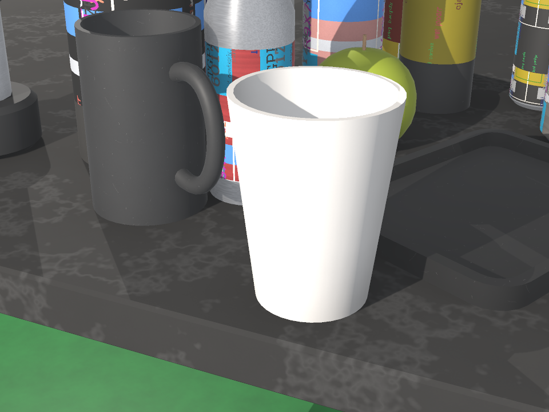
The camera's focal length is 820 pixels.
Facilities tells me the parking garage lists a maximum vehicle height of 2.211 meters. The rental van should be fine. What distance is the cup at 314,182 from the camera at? Roughly 0.336 meters from the viewpoint.
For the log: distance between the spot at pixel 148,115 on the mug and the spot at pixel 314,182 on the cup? About 0.136 meters, straight-line.
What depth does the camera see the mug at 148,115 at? Roughly 0.437 meters from the viewpoint.
